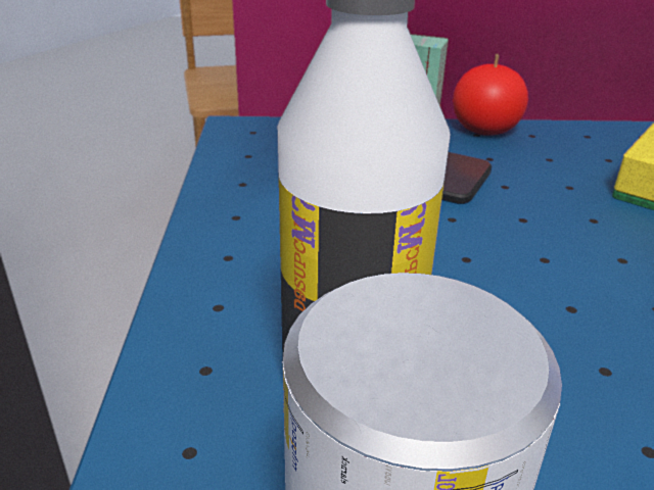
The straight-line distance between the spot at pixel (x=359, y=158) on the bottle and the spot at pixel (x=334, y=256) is 4.1cm.
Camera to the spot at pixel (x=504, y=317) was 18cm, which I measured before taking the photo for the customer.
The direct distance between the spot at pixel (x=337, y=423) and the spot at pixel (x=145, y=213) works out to 221.3cm.
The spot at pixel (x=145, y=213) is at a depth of 226.2cm.
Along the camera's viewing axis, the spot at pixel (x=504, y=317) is 18cm out.
